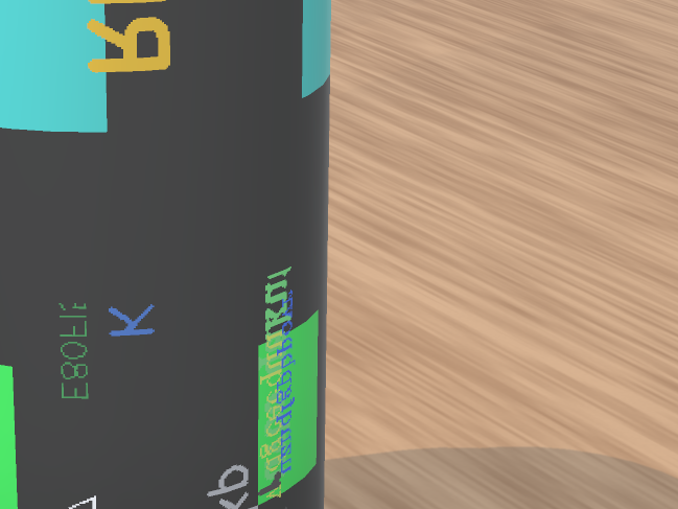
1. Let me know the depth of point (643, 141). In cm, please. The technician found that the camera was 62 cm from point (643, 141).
62 cm.
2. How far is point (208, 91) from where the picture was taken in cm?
Around 32.2 cm.
